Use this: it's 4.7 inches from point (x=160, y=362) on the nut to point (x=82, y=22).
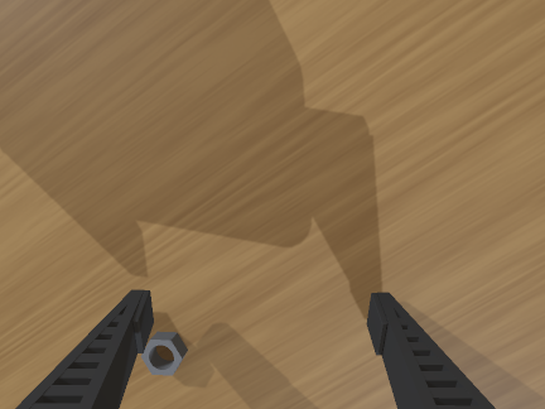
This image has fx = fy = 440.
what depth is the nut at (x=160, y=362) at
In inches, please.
About 6.1 inches
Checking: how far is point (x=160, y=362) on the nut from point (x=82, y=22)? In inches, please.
4.7 inches
